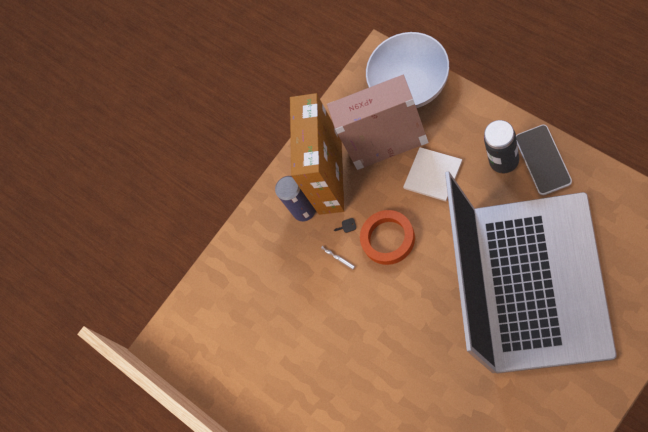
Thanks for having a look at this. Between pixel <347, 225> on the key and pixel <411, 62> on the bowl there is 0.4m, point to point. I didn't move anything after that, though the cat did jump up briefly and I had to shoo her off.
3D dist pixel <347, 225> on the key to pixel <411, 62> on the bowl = 0.4m
